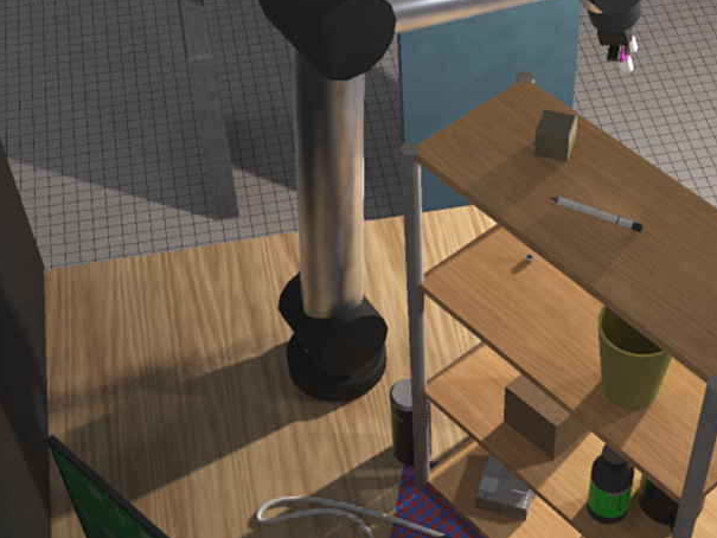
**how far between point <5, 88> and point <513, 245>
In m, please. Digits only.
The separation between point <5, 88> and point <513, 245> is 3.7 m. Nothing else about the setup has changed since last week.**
3.7

